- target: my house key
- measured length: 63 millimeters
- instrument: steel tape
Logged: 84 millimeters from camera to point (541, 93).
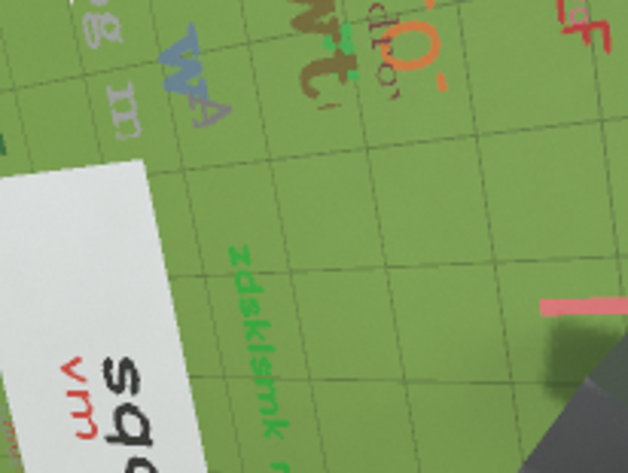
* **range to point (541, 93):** 84 millimeters.
